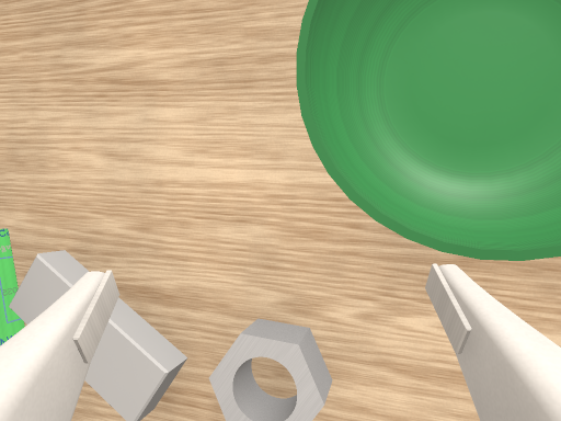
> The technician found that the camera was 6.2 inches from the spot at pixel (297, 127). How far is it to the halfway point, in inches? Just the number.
3.1
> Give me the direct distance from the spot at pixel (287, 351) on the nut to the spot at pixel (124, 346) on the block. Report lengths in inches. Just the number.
2.8
